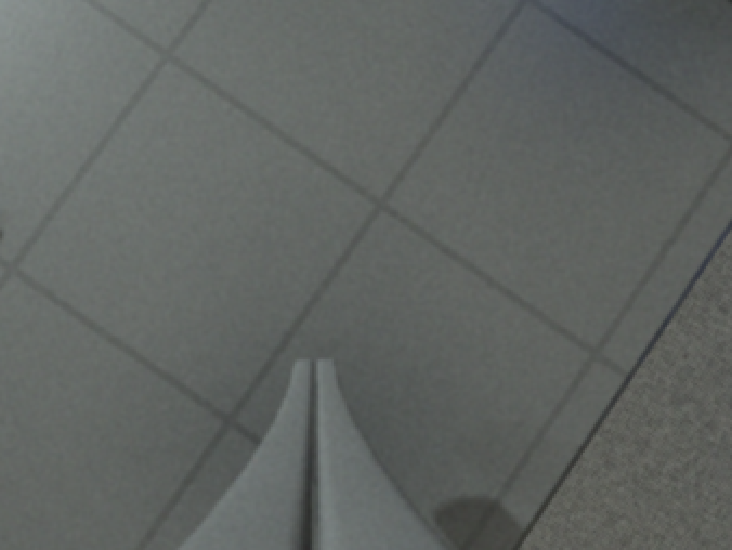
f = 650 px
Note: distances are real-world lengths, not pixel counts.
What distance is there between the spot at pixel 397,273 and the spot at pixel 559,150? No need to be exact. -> Approximately 4 centimetres
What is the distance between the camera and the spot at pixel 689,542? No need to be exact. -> Approximately 105 centimetres
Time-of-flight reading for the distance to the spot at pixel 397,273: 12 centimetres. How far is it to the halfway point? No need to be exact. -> 6 centimetres
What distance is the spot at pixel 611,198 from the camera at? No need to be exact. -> Approximately 12 centimetres
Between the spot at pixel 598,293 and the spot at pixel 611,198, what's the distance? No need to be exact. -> Approximately 2 centimetres
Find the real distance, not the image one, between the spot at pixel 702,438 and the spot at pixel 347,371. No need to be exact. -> Approximately 110 centimetres
